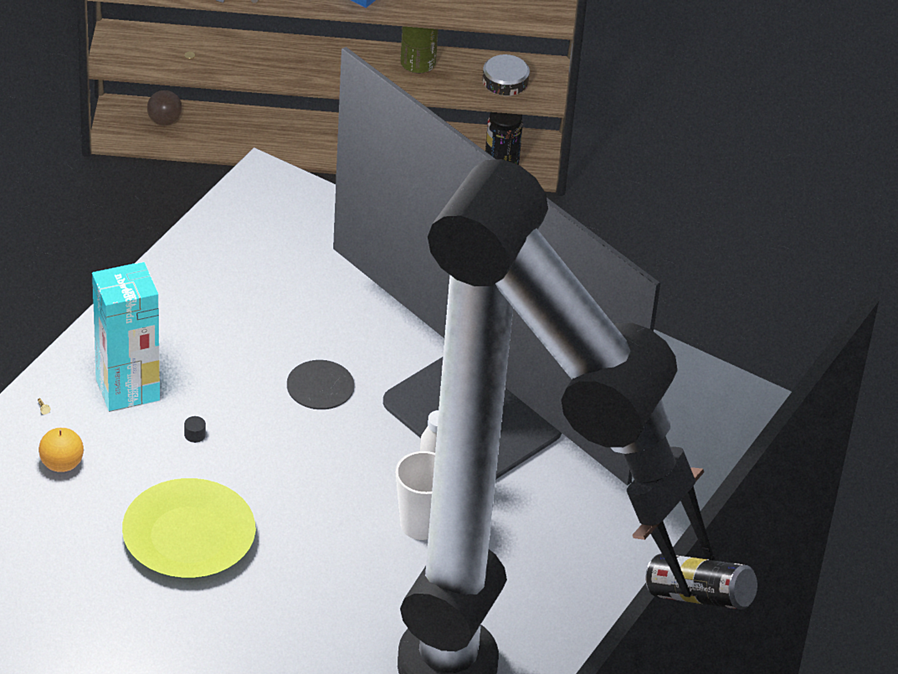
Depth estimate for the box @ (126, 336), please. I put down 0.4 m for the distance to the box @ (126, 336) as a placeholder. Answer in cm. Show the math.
Real size ≈ 8.9 cm
Endpoints: (95, 338), (158, 335)
Apparent size = √((158 - 95)² + (338 - 335)²) = 63 px
Focal length ≈ 3090 px
Depth = focal length · real size / apparent size = 3090 · 8.9 / 63 = 436.5 cm
